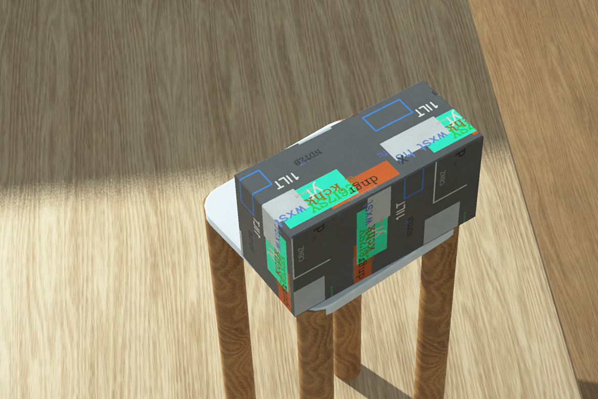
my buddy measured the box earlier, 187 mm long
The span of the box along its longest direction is 187 mm.
